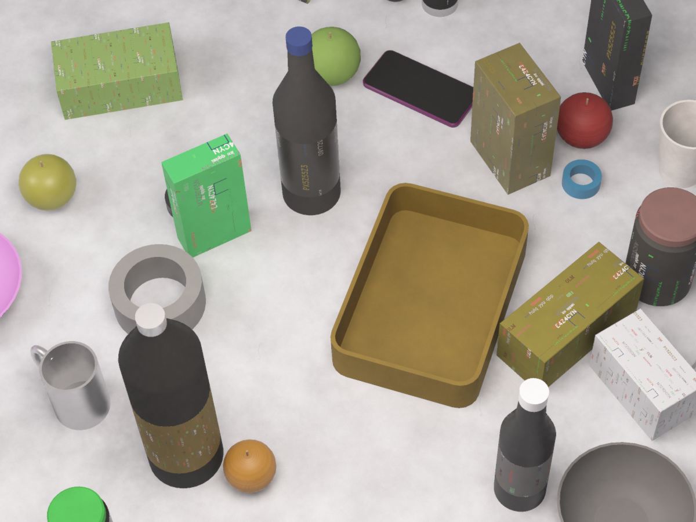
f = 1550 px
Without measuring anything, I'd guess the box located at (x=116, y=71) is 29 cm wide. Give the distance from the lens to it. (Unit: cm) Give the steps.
True size ≈ 10.6 cm
Endpoints: (109, 32), (122, 109)
Size in pixels = sqrt((122 - 109)^2 + (109 - 32)^2) = 78 px
Distance = focal length * true size / size in pixels = 1550 * 10.6 / 78 = 210.6 cm
